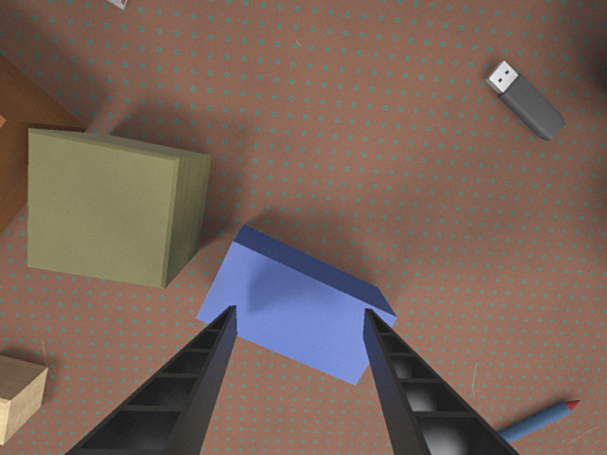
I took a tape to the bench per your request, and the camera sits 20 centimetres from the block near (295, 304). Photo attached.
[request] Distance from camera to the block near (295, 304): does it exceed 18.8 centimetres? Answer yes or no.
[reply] yes
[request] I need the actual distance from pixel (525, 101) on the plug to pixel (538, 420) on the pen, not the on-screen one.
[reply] 25.8 centimetres
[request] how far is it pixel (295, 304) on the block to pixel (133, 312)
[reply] 13.2 centimetres
